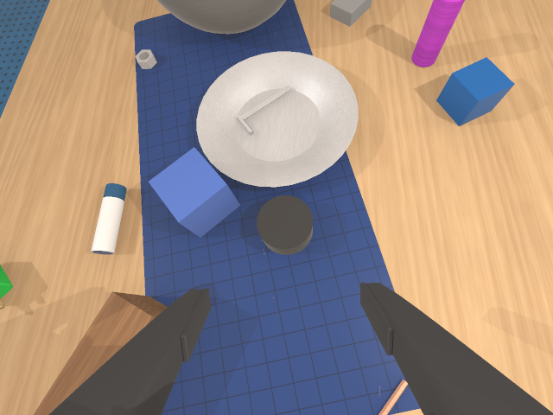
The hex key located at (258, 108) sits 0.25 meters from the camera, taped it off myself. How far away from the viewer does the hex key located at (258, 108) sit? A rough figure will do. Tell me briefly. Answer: Depth: 0.25 meters.
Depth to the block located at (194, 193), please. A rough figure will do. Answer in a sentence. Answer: That's 0.19 meters.
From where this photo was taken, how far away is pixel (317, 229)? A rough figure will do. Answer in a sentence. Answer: It's 0.21 meters away.
